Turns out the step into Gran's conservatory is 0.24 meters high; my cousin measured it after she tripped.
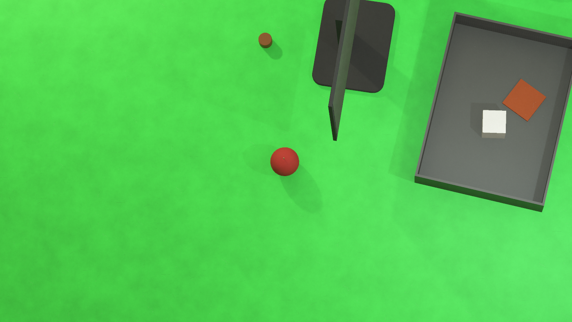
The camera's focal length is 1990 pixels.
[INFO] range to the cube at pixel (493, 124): 4.55 meters
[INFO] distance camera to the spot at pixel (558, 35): 4.57 meters
